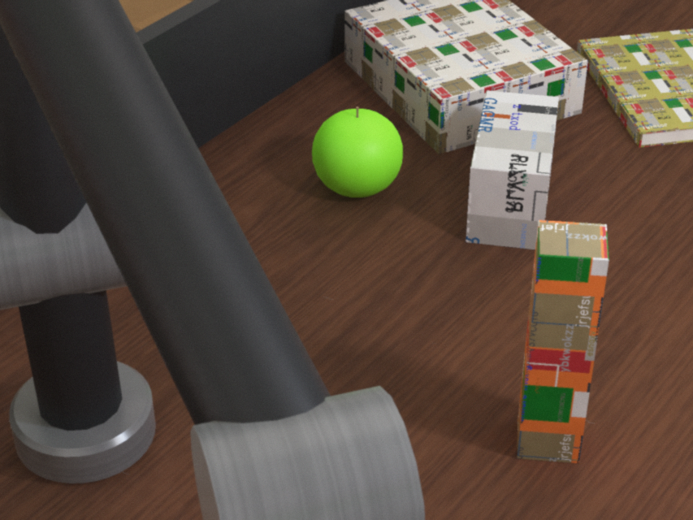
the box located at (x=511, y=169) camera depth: 44 inches
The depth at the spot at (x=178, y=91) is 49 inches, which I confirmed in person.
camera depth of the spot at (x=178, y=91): 49 inches
